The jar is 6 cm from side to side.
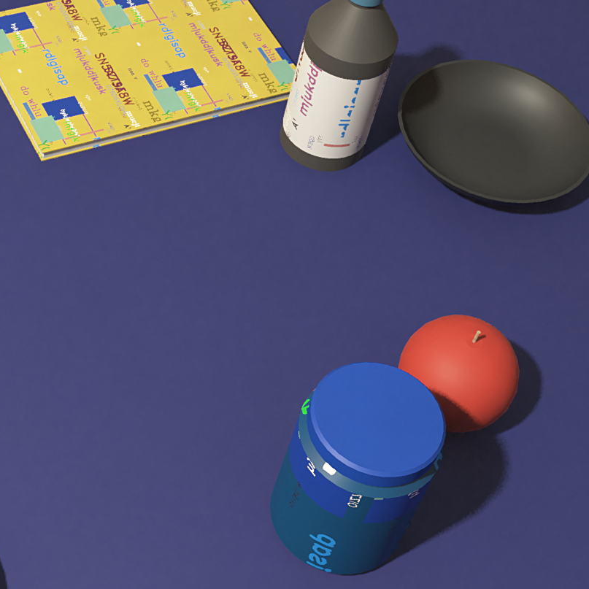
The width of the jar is 6 cm.
